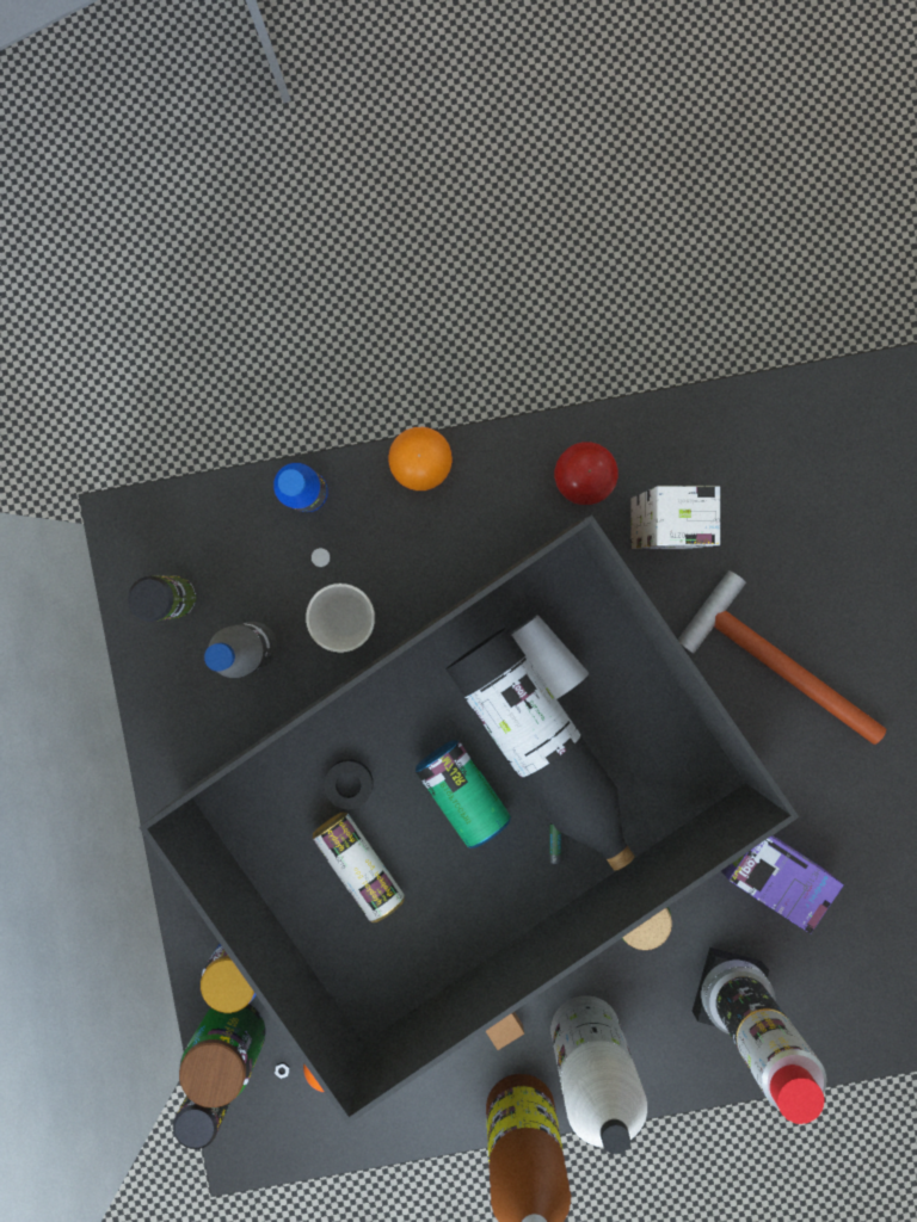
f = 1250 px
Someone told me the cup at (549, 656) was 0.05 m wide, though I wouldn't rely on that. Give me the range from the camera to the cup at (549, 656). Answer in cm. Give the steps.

True size ~ 4.4 cm
Edges: (533, 665), (563, 645)
Size in the image = sqrt((563 - 533)**2 + (665 - 645)**2) = 36 px
Distance = focal length * true size / size in the image = 1250 * 4.4 / 36 = 152.8 cm
